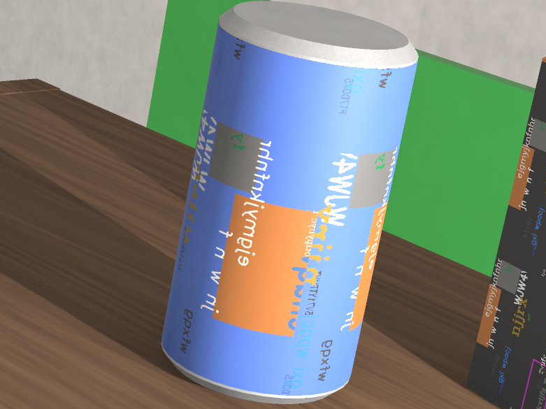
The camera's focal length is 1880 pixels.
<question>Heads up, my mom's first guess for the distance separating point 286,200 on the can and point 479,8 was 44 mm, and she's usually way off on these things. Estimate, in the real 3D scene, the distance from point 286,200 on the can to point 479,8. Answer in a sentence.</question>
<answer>A string stretched from point 286,200 on the can to point 479,8 would measure 3811 mm.</answer>
